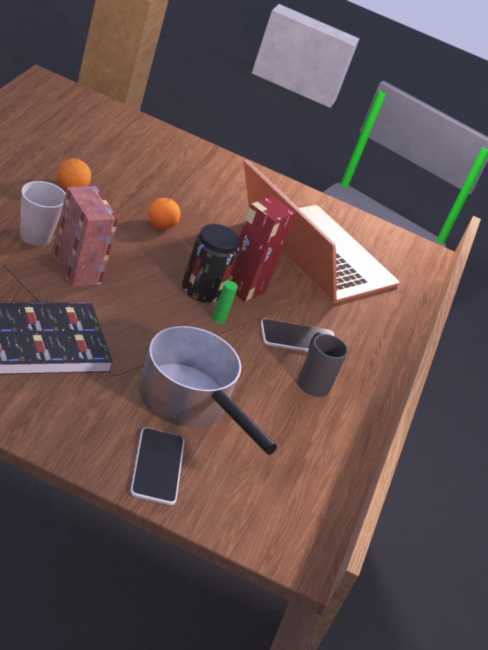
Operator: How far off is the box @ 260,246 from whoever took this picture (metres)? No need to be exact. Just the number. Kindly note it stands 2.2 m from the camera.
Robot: 2.2
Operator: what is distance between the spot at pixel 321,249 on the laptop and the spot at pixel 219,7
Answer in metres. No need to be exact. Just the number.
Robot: 3.8
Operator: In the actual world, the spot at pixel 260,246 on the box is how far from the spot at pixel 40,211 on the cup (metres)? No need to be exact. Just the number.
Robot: 0.4
